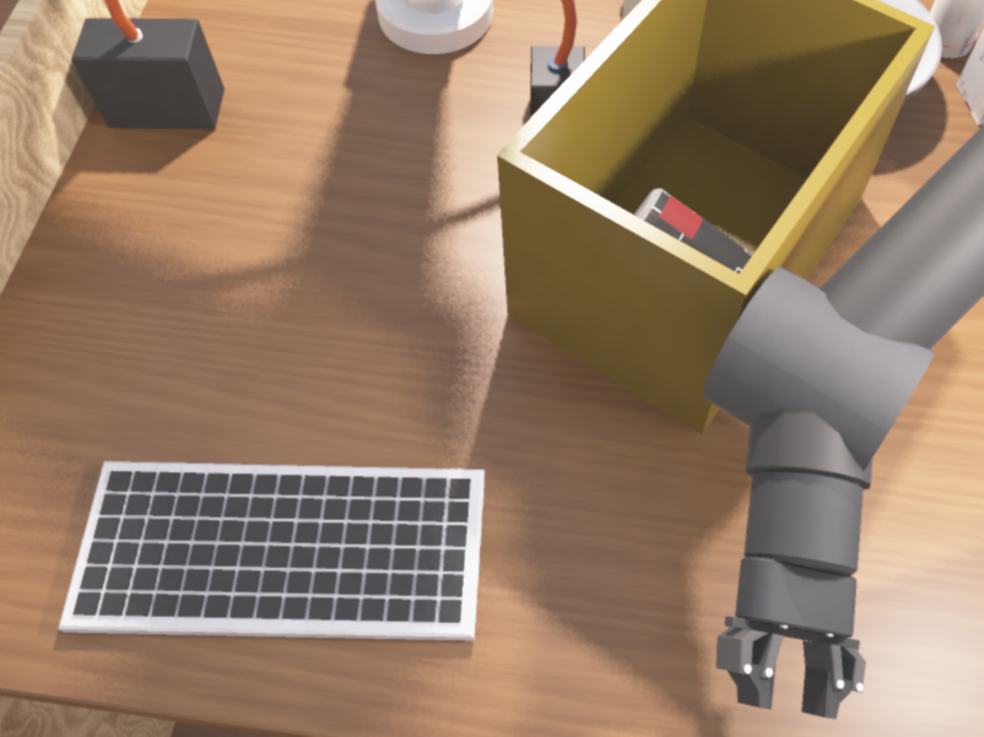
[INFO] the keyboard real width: 5.2 inches.
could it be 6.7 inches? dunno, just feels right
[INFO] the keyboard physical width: 5.2 inches.
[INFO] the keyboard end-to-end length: 11.8 inches.
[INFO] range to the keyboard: 30.4 inches.
